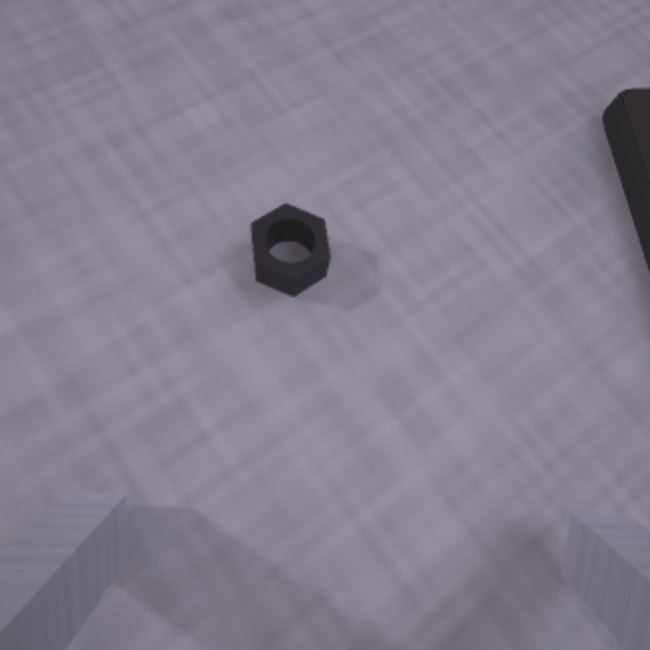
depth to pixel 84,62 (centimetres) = 14
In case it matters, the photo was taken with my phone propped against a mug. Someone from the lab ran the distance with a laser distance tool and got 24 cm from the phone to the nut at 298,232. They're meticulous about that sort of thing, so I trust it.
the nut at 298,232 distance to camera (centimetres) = 24
